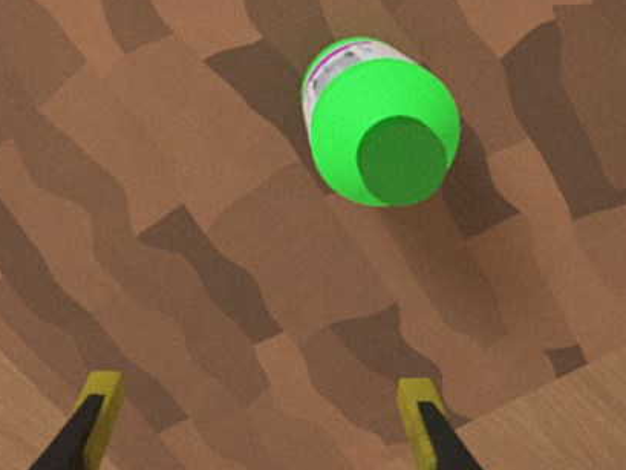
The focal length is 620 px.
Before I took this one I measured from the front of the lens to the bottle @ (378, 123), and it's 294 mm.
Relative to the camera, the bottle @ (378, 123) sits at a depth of 294 mm.
